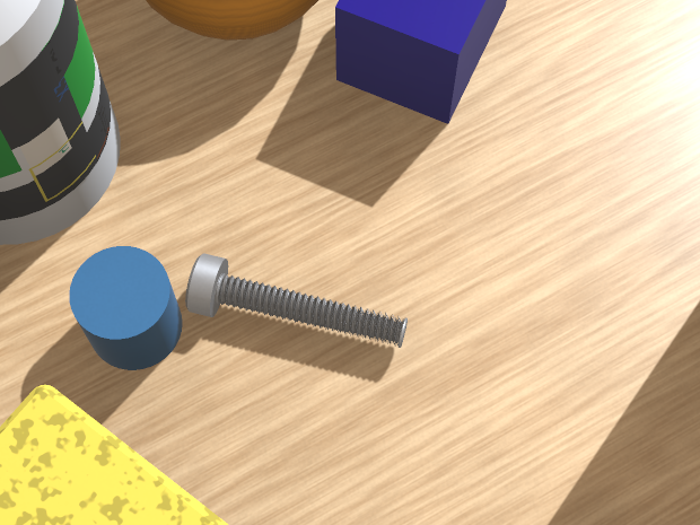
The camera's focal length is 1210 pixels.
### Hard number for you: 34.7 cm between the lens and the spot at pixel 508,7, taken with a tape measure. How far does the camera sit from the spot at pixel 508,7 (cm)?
34.7 cm

